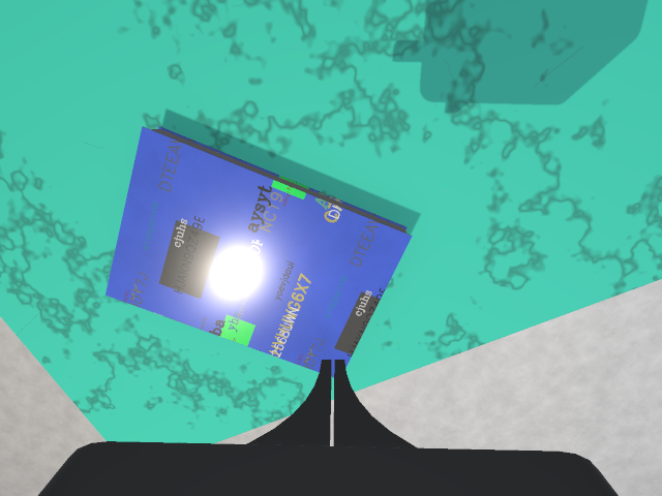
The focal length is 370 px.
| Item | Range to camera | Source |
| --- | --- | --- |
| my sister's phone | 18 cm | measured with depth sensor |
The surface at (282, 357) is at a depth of 31.7 cm.
